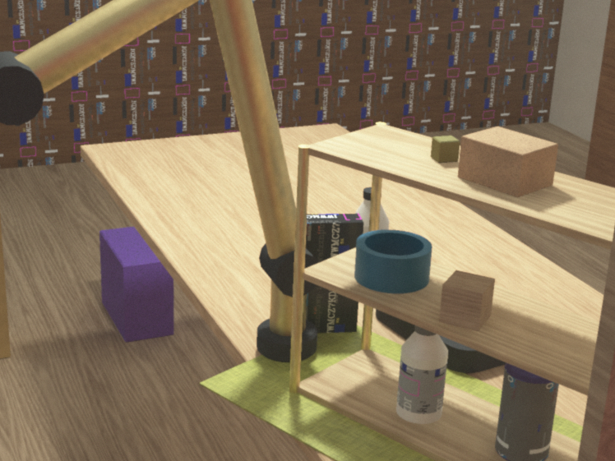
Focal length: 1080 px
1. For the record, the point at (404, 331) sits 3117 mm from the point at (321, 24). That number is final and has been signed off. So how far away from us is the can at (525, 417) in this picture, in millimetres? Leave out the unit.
1263
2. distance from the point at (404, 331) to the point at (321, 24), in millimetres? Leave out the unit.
3117
